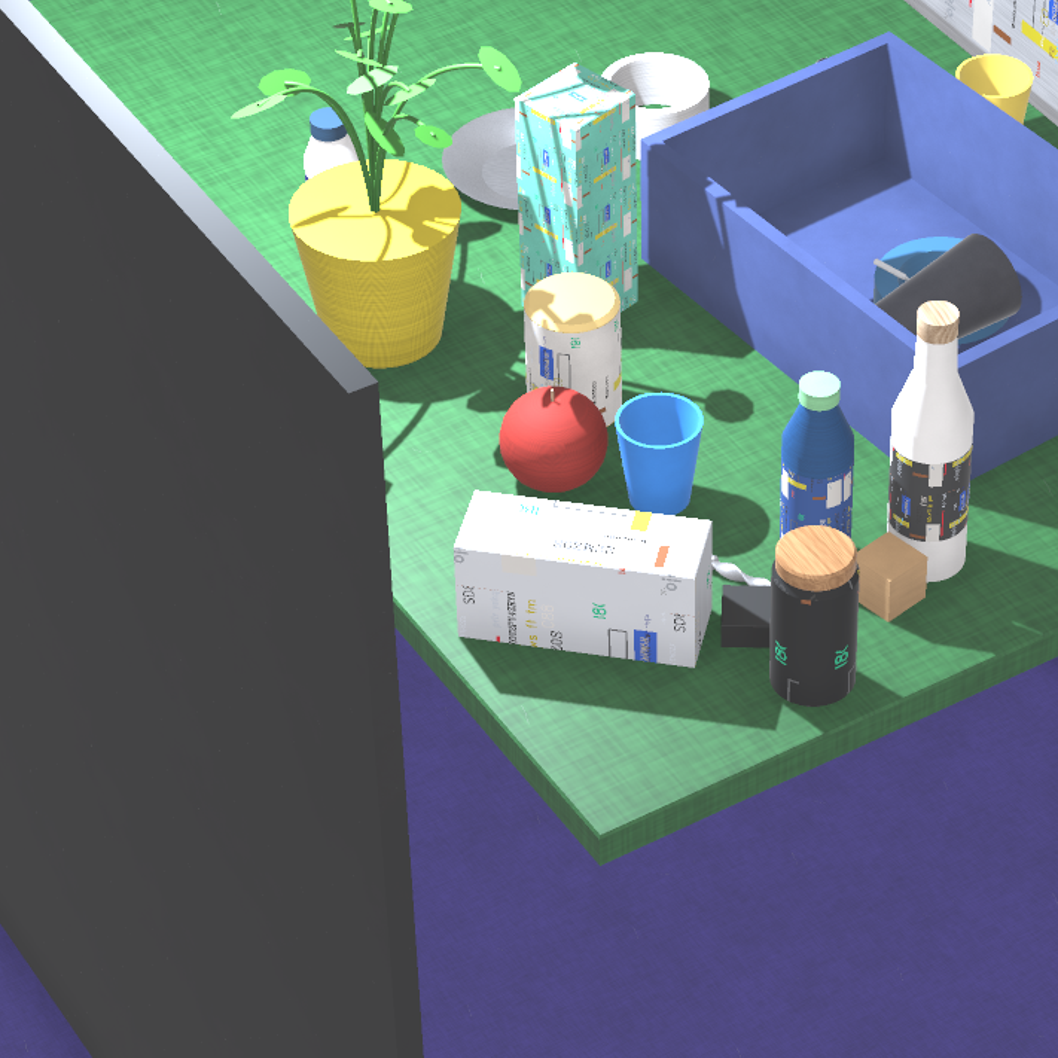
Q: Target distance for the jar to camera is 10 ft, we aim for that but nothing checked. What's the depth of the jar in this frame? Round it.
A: 9 ft
